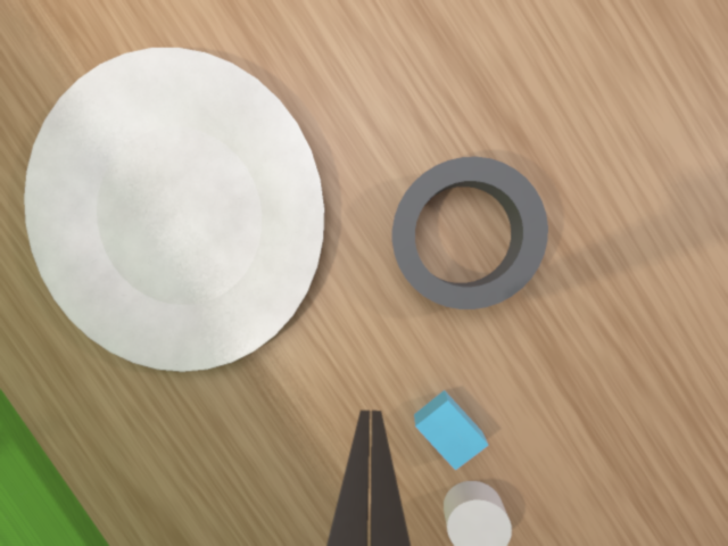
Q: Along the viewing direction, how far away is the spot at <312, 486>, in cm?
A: In camera coordinates, the spot at <312, 486> has a depth of 28.1 cm.
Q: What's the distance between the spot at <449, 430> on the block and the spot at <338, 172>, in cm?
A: In the real scene, the spot at <449, 430> on the block and the spot at <338, 172> are separated by 22.4 cm, point to point.
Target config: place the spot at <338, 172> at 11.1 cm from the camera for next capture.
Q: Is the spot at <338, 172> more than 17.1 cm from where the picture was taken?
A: Yes.
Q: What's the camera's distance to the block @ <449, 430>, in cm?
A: The block @ <449, 430> has a depth from the camera of 24.6 cm.
